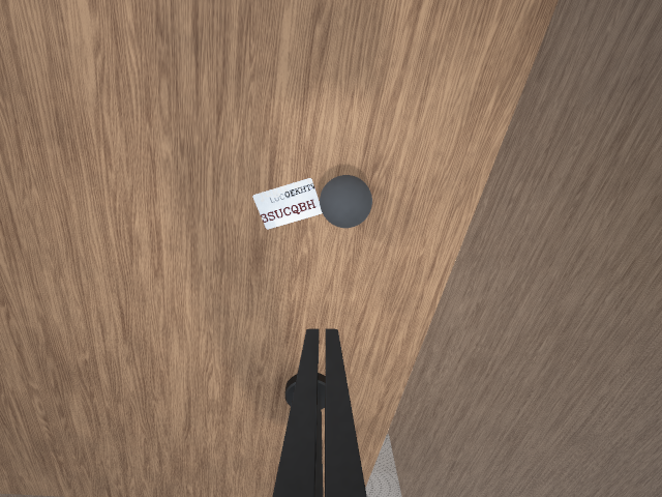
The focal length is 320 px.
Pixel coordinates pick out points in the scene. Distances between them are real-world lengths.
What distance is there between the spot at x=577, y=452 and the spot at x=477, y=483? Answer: The spot at x=577, y=452 and the spot at x=477, y=483 are 650 mm apart.
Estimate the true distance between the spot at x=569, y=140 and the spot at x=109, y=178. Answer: A straight line from the spot at x=569, y=140 to the spot at x=109, y=178 would be 1403 mm long.
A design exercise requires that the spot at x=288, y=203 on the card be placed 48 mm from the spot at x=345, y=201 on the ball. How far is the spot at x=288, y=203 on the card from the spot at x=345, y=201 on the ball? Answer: Taking depth into account, the spot at x=288, y=203 on the card and the spot at x=345, y=201 on the ball are 103 mm apart.
